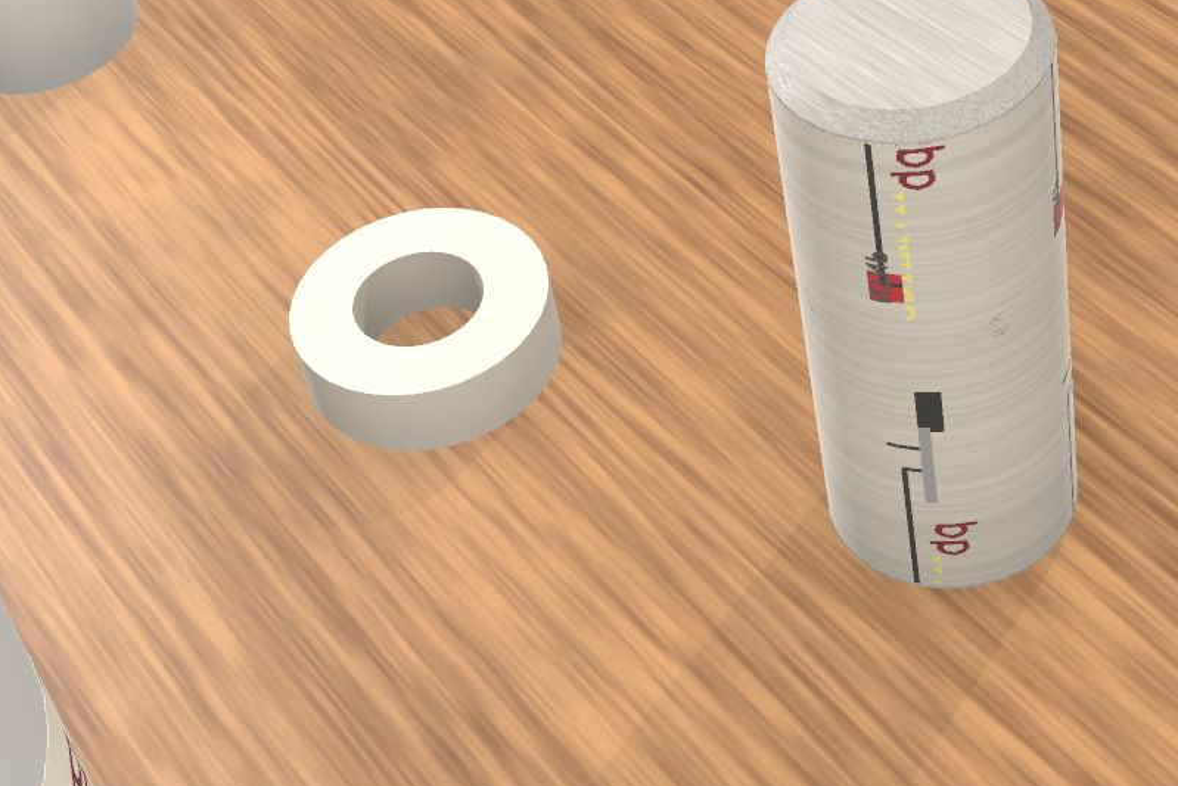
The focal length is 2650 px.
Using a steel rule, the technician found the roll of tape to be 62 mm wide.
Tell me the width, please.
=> 62 mm
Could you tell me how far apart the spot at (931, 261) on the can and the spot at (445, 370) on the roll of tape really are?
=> around 152 mm
